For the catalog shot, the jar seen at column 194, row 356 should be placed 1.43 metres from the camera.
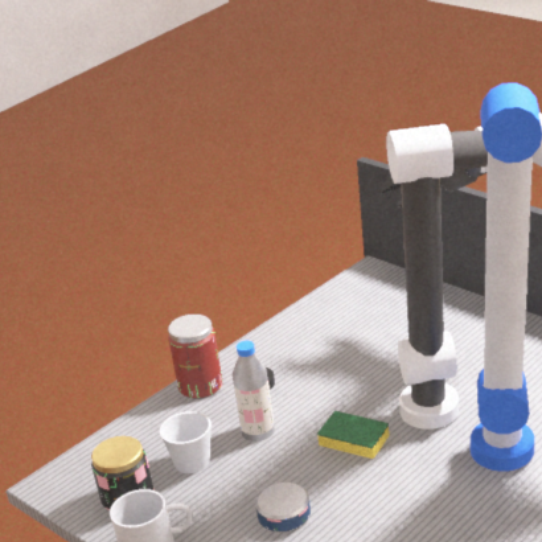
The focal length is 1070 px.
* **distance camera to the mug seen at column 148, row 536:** 1.6 metres
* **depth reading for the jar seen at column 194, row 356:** 1.92 metres
